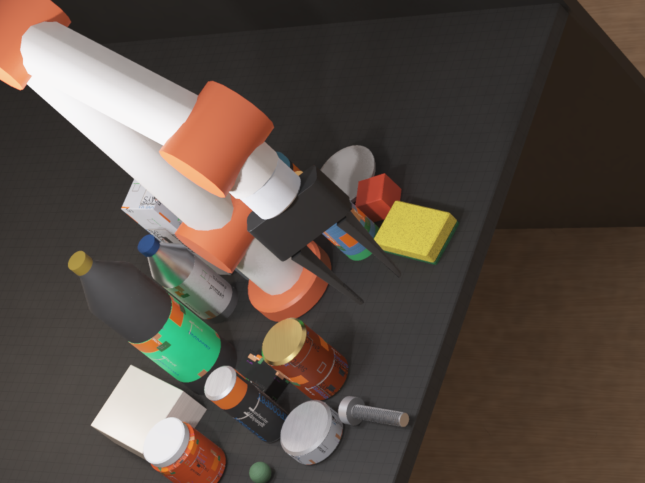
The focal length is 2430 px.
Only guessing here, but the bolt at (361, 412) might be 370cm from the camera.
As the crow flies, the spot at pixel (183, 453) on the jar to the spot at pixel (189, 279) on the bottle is 28cm.
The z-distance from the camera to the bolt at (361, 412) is 325cm.
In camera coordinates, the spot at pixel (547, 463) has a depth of 389cm.
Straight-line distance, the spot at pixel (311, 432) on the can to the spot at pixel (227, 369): 14cm.
